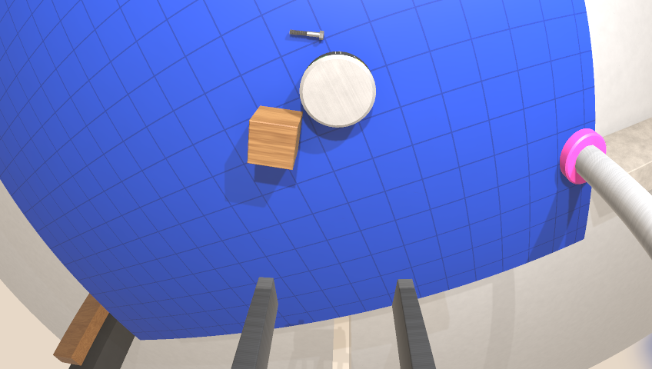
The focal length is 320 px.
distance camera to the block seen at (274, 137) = 0.35 meters
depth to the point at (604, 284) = 1.779 meters
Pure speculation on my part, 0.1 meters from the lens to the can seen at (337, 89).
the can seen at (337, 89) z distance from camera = 0.338 meters
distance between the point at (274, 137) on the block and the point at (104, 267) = 0.549 meters
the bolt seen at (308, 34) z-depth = 0.332 meters
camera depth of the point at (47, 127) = 0.406 meters
